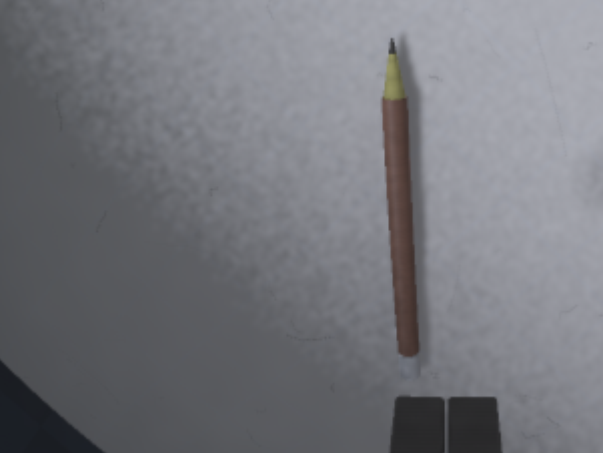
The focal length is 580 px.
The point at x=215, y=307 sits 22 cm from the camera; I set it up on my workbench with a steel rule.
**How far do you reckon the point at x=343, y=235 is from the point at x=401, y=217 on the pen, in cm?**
Approx. 2.4 cm.

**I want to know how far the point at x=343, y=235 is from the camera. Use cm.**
Approx. 19.4 cm.

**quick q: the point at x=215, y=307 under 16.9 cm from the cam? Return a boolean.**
False

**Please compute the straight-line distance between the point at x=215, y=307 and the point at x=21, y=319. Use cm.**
Approx. 10.8 cm.

